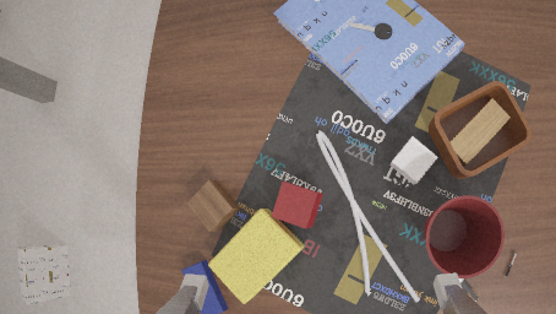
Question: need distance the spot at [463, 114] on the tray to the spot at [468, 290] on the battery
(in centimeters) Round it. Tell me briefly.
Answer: Roughly 21 cm.

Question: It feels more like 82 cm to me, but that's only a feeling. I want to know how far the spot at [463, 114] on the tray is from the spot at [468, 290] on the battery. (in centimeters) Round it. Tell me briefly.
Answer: Just about 21 cm.

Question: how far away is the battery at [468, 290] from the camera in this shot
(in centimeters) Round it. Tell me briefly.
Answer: Approximately 33 cm.

